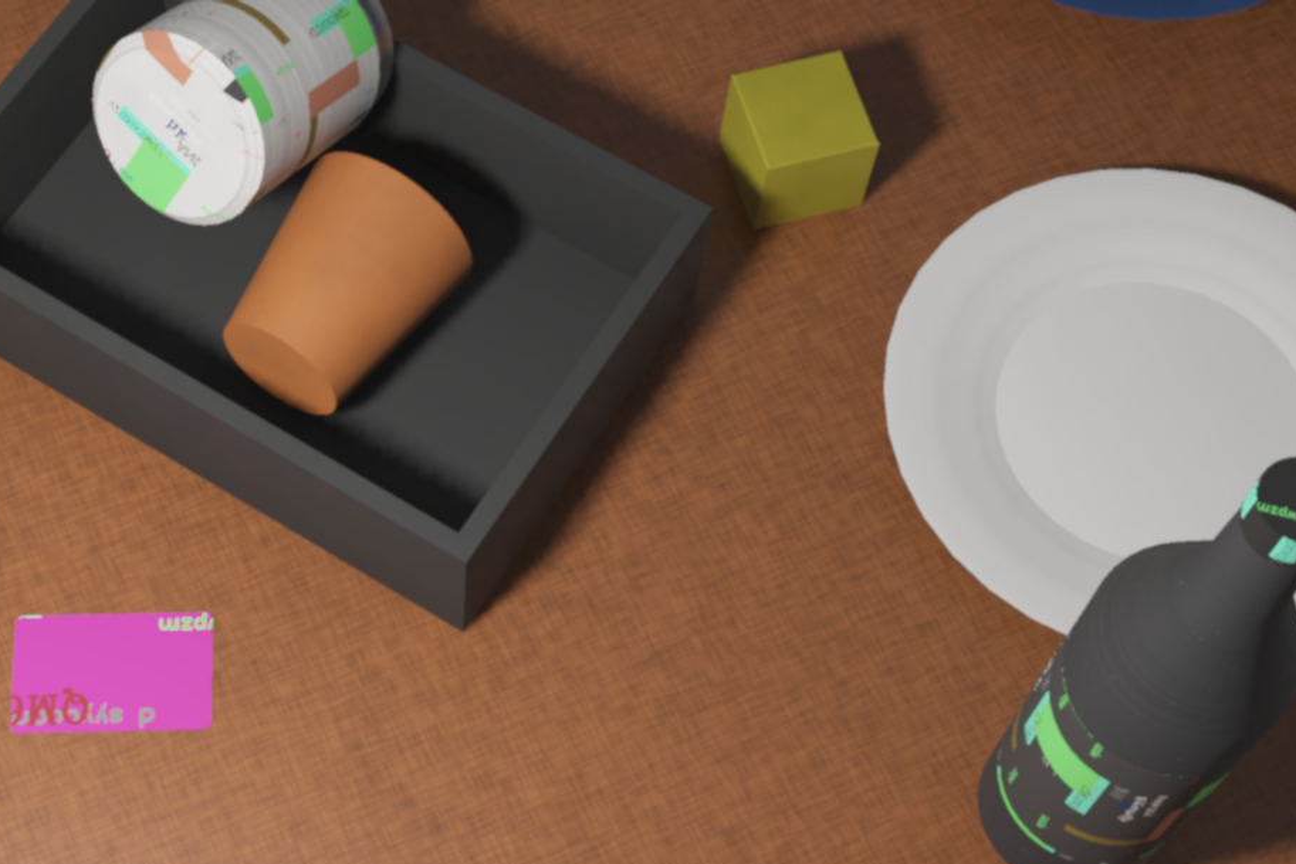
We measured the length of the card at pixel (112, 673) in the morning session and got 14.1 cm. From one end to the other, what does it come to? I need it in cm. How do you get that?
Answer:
Physical span: about 14.1 cm (as stated)
Answer: 14.1 cm
